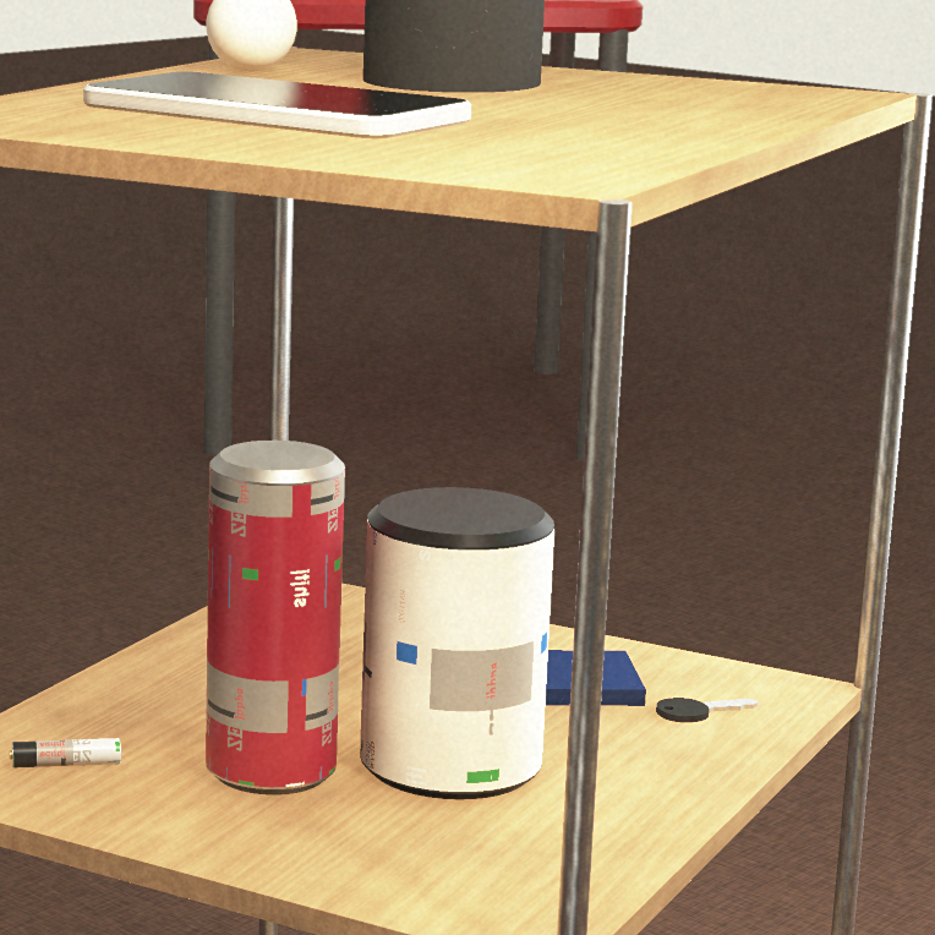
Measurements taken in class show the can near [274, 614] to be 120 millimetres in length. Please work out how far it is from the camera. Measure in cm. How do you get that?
Real span = 12.0 cm (as stated)
Edge pixels: (270, 793), (277, 441)
Span in the image = sqrt((277 - 270)^2 + (793 - 441)^2) = 352 px
Focal length: about 2460 px
Depth = focal length * real span / span in the image = 2460 * 12.0 / 352 = 83.9 cm
